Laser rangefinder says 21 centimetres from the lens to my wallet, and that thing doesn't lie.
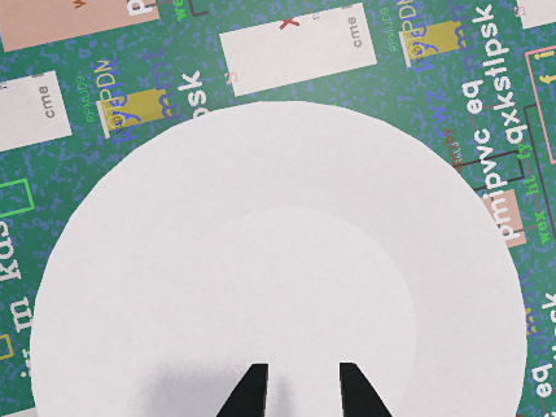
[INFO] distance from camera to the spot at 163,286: 25 centimetres
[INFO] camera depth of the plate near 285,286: 25 centimetres
